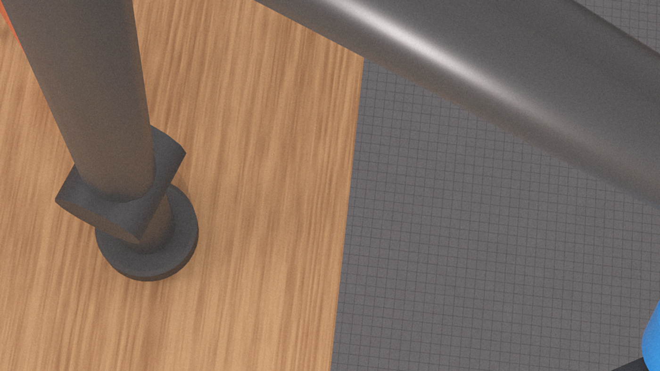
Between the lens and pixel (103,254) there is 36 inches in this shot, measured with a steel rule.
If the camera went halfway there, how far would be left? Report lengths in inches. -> Going by the figure you gave, it's 18 inches.
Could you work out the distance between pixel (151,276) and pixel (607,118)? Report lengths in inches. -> The distance from pixel (151,276) to pixel (607,118) is 24.3 inches.
